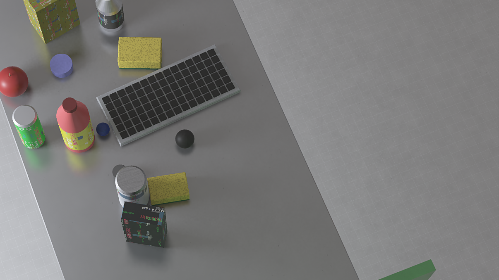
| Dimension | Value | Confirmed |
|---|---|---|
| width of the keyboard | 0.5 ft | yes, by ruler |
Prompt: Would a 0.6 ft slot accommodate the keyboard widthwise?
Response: yes

